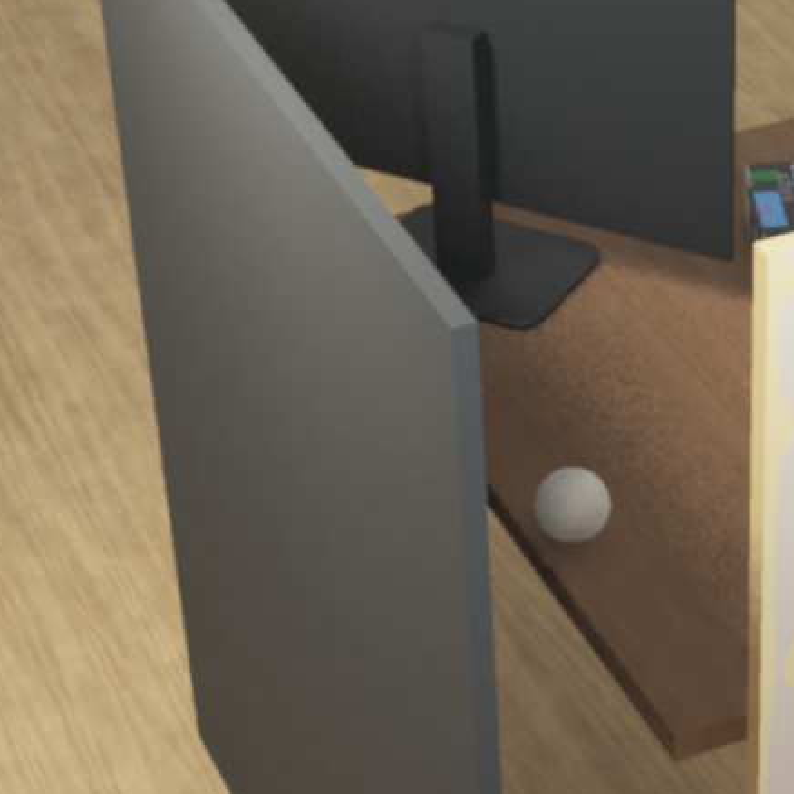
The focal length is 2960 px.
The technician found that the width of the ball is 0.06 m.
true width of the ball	0.06 m
